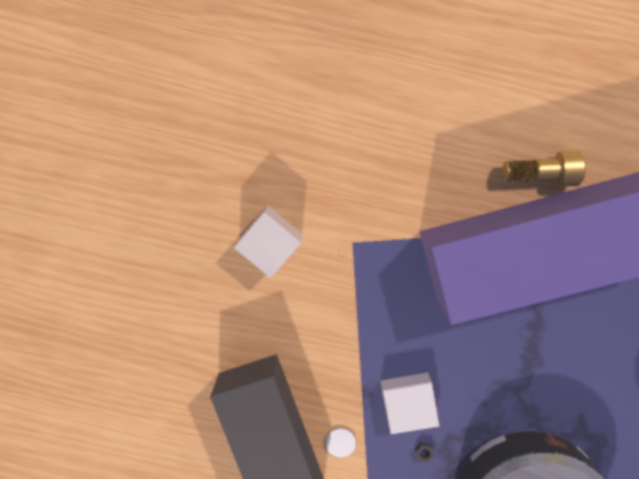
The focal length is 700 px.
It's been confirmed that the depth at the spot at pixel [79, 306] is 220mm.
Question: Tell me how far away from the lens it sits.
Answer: 220mm

